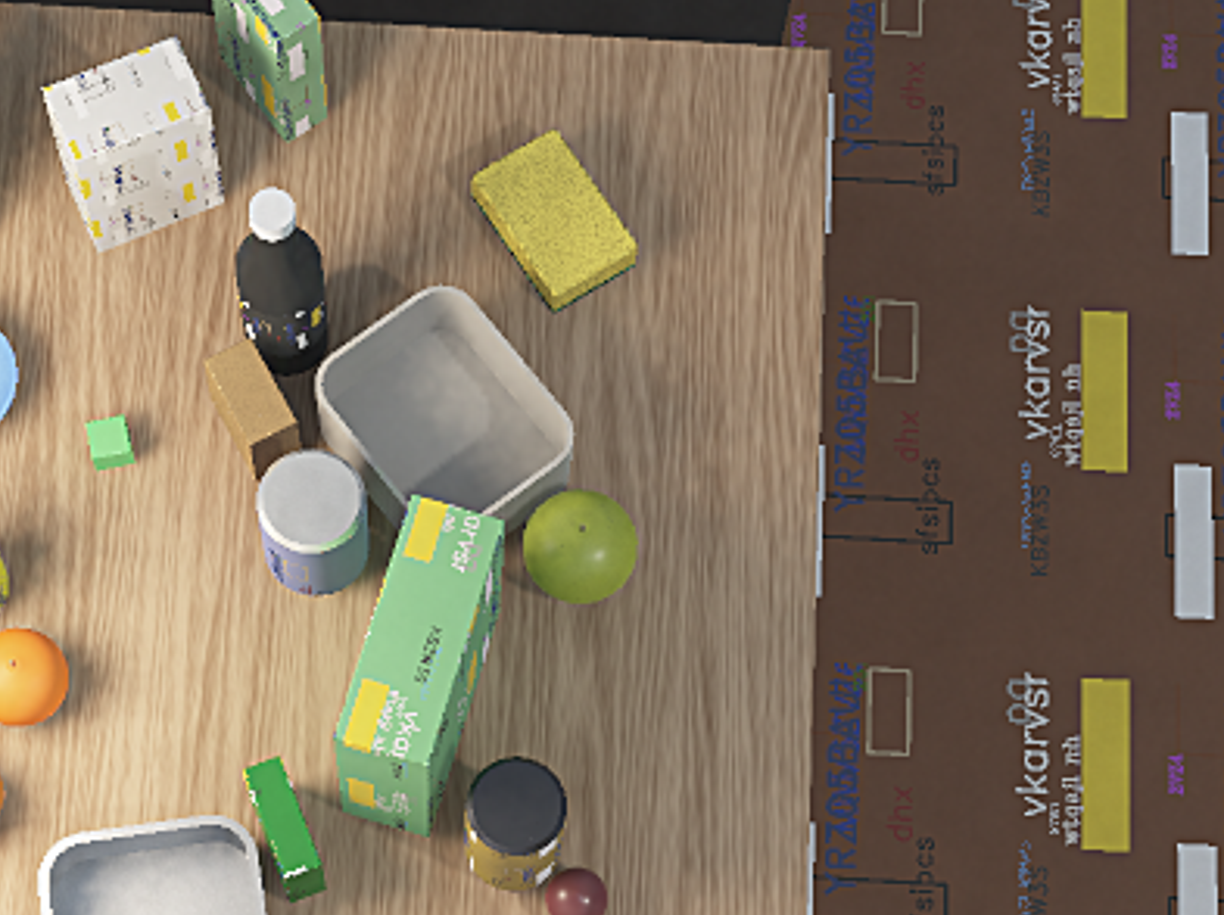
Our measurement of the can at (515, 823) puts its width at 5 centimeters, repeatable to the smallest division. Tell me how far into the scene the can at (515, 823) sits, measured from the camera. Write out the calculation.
True size ≈ 5.0 cm, as given
Opposite edges: (465, 823), (562, 823)
Apparent size = 562 - 465 = 97 px
Focal length ≈ 3300 px
Depth = focal length * true size / apparent size = 3300 * 5.0 / 97 = 170.1 cm
